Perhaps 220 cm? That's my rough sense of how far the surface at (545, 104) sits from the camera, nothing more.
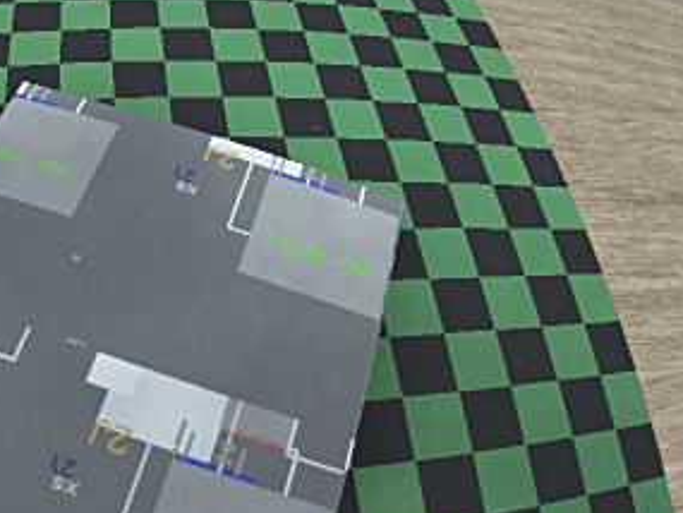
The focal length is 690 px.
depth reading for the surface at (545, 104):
167.6 cm
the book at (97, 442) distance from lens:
14.3 cm
